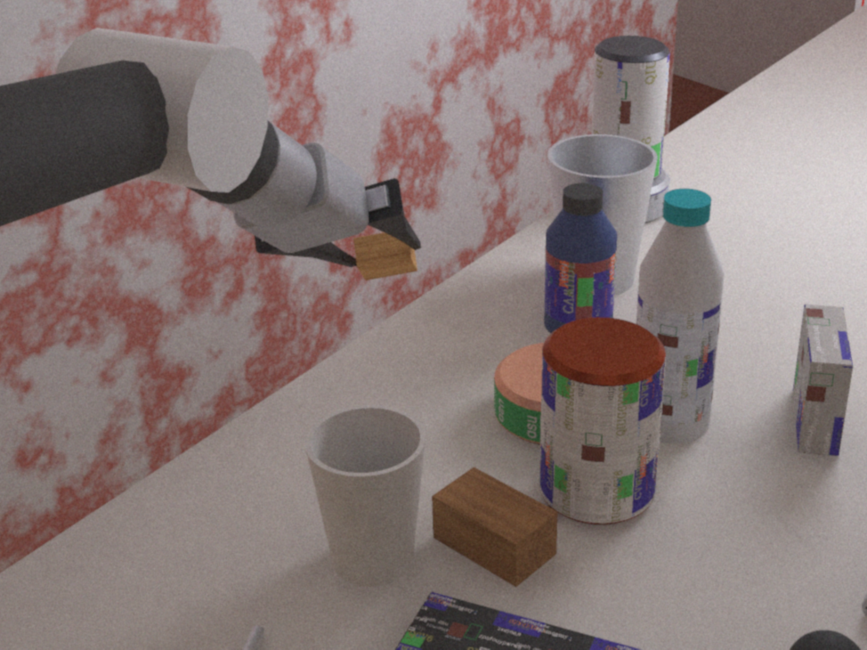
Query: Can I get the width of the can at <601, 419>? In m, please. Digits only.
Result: 0.072
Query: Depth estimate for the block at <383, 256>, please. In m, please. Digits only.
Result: 0.87
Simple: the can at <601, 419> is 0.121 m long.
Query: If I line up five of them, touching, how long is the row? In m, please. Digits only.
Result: 0.605
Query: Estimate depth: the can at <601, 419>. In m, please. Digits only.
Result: 0.697
